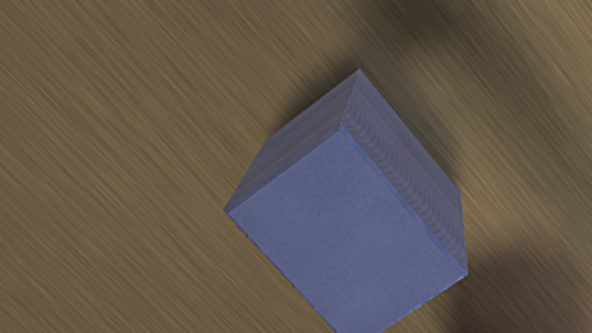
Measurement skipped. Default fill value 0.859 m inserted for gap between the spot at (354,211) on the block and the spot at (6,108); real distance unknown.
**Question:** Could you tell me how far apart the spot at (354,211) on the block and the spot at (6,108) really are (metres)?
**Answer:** 0.13

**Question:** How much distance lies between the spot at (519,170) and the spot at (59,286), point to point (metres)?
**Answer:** 0.164

